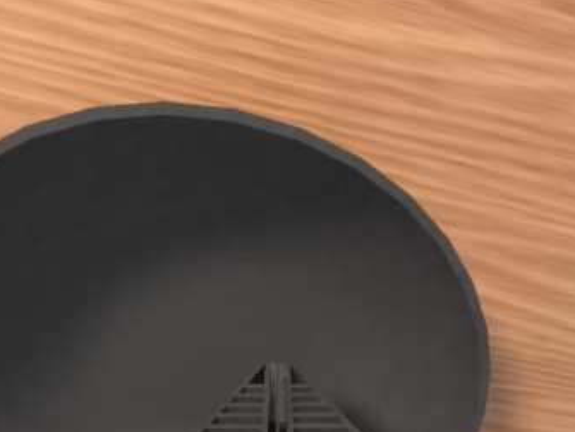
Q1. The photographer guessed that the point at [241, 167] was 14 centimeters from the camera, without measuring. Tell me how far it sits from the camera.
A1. approximately 14.3 centimeters

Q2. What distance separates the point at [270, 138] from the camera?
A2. approximately 12.2 centimeters

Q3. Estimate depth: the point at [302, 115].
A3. approximately 16.2 centimeters

